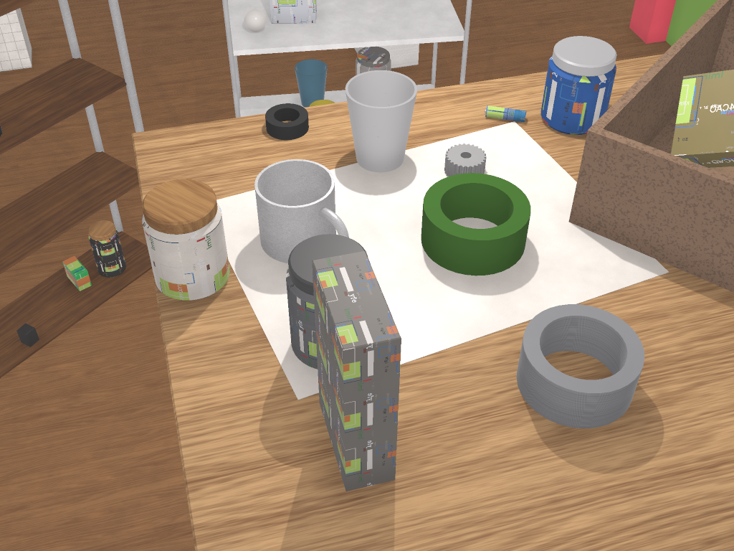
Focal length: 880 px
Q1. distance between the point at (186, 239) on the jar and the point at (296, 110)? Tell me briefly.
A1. They're about 33.7 cm apart.

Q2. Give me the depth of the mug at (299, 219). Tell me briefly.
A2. That's 88 cm.

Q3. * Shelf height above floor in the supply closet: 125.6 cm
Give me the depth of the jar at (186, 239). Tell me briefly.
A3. 82.2 cm.

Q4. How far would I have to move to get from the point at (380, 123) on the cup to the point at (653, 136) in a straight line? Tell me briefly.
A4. approx 34.8 cm

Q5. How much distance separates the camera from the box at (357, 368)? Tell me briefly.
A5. Its depth is about 61.9 cm.

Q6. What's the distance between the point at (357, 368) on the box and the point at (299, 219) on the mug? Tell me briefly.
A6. My estimate is 29.4 cm.

